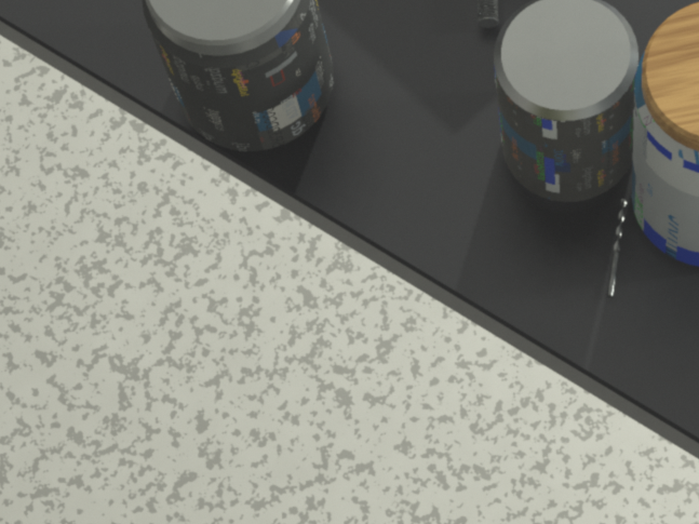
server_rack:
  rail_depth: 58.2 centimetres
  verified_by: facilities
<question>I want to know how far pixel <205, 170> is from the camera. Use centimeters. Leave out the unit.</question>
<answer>207.5</answer>
